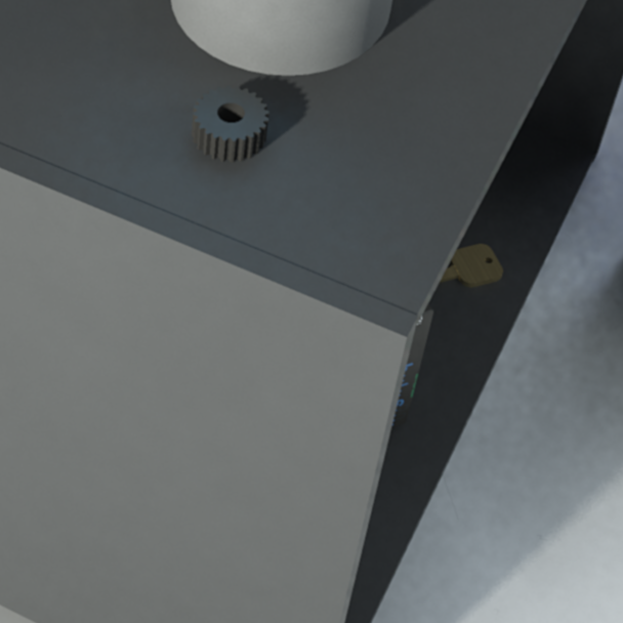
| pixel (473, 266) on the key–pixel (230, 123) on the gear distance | 0.39 m |
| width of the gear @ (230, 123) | 0.023 m |
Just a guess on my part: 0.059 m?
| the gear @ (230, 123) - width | 0.023 m |
